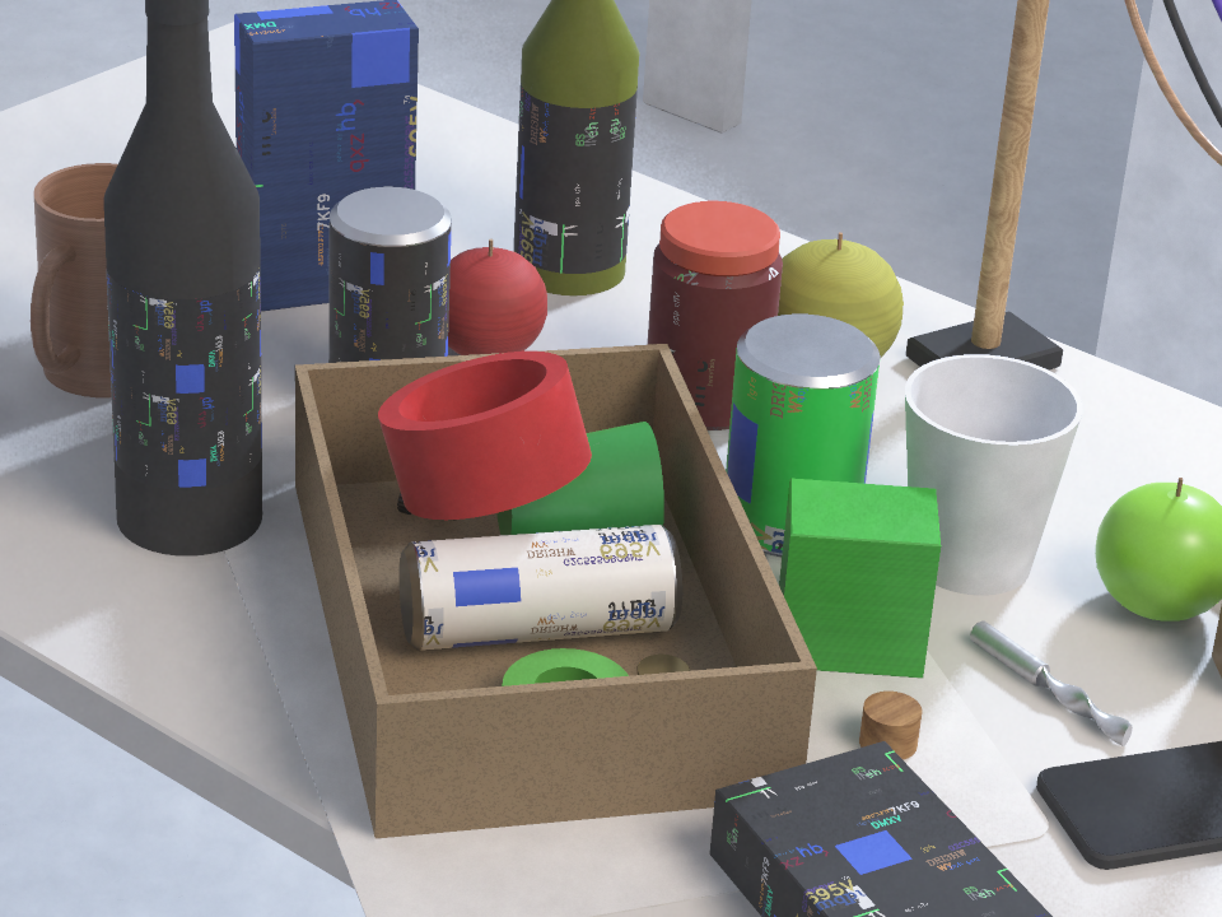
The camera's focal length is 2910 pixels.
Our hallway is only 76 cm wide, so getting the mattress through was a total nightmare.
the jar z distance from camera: 158 cm
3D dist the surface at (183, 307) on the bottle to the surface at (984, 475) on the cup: 41 cm
